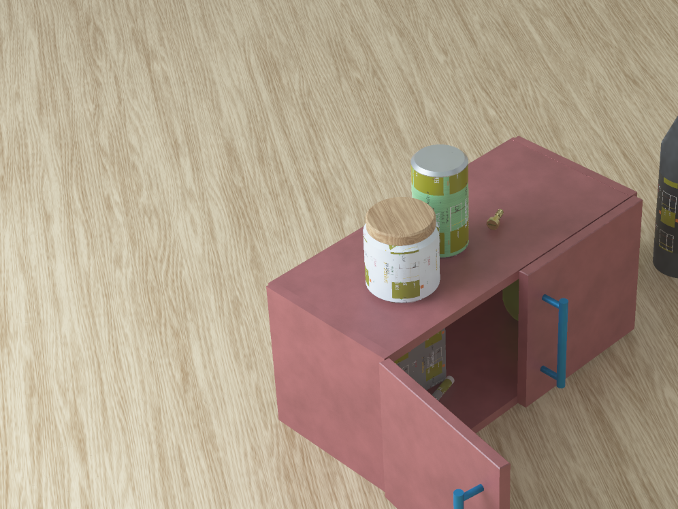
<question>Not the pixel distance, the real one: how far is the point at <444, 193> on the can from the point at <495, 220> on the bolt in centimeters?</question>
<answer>The direct distance between the point at <444, 193> on the can and the point at <495, 220> on the bolt works out to 12 centimetres.</answer>
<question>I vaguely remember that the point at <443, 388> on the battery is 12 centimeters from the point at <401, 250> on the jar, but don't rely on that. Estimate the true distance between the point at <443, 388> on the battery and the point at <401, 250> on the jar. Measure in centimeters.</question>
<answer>From the point at <443, 388> on the battery to the point at <401, 250> on the jar it is 27 centimetres.</answer>
